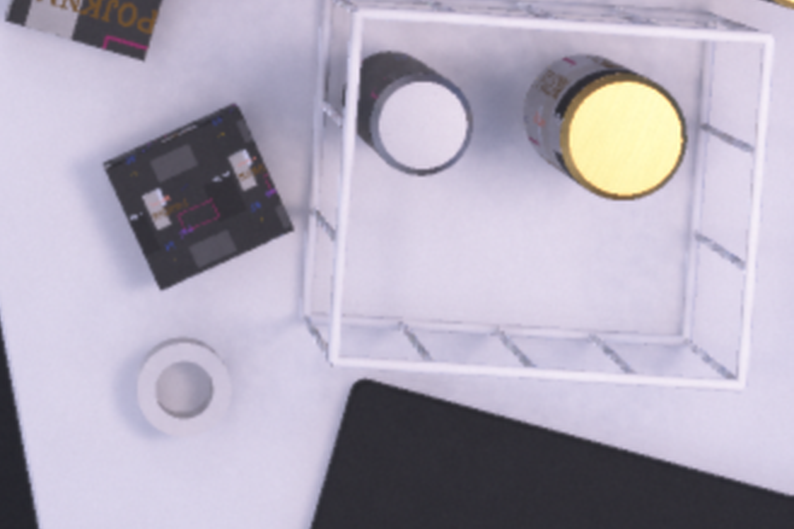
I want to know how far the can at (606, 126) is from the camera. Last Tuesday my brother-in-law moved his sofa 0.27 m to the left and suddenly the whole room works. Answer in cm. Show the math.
True span ≈ 6.5 cm
Edges: (577, 182), (633, 70)
Span in the image = √((633 − 577)² + (182 − 70)²) = 125 px
Focal length ≈ 3470 px
Distance from the camera = focal length × true span / span in the image = 3470 × 6.5 / 125 = 180.4 cm
